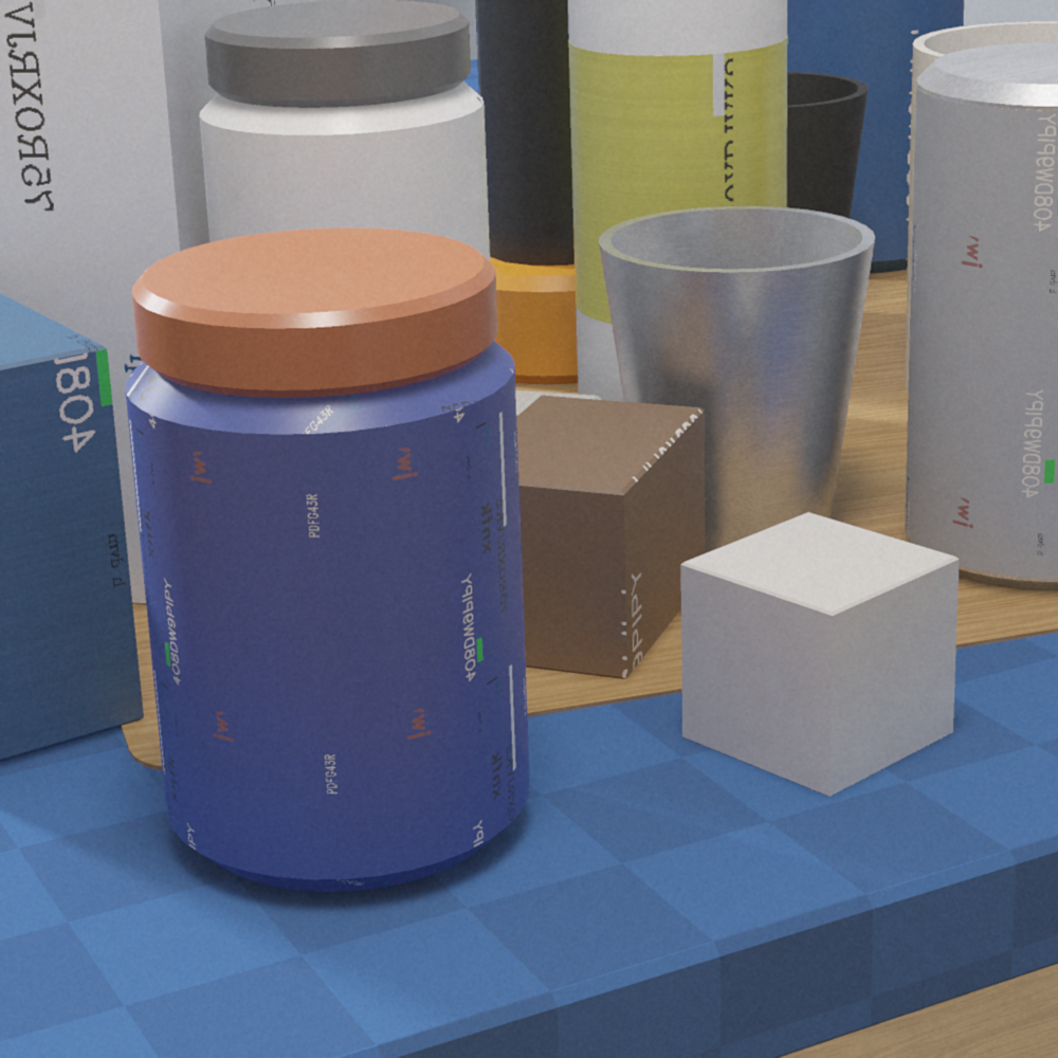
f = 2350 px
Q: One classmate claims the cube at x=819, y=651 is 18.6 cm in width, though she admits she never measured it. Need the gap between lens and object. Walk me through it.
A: Actual span ≈ 5.7 cm
Opposite edges: (682, 650), (954, 659)
Apparent span = √((954 − 682)² + (659 − 650)²) = 272 px
Depth = focal length × actual span ÷ apparent span = 2350 × 5.7 ÷ 272 = 49.2 cm
